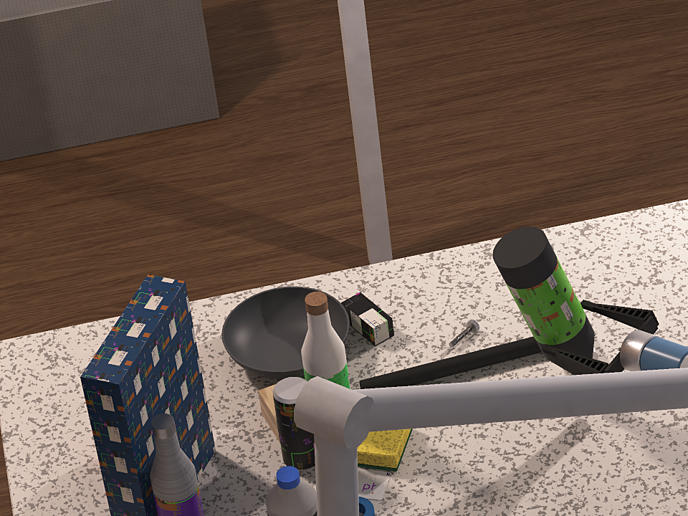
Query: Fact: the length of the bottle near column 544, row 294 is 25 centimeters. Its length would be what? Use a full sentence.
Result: The span of the bottle near column 544, row 294 along its longest direction is 25 centimeters.
